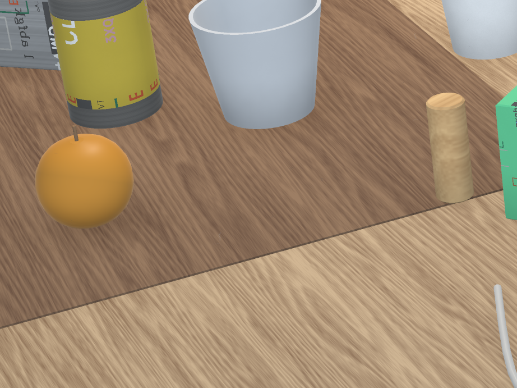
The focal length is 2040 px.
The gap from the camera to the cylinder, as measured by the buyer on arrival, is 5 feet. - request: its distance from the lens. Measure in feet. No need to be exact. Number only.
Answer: 5
